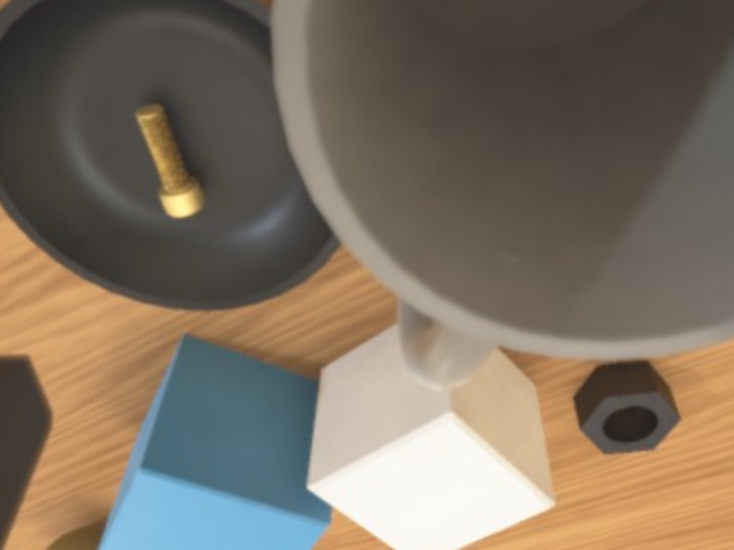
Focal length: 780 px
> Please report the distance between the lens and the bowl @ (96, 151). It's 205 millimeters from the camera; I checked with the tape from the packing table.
205 millimeters
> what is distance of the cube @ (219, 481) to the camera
212 millimeters
